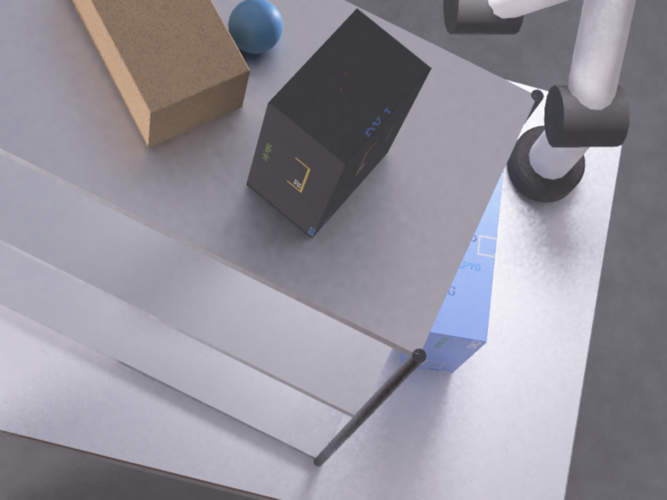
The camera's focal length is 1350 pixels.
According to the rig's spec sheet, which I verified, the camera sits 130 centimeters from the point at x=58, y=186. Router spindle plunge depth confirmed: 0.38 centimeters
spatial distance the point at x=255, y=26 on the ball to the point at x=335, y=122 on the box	18.1 centimeters
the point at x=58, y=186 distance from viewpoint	130 centimeters
